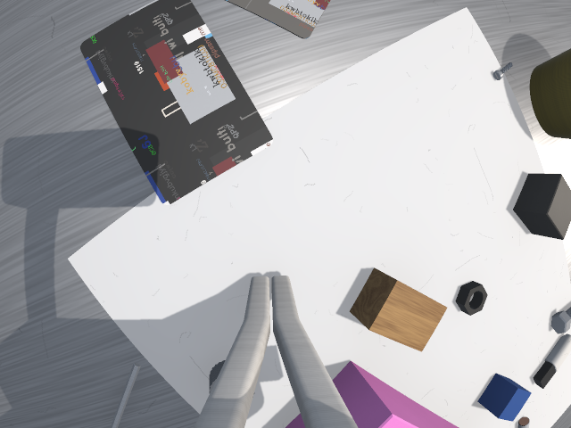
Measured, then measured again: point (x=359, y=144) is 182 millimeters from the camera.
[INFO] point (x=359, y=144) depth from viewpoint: 182 millimeters
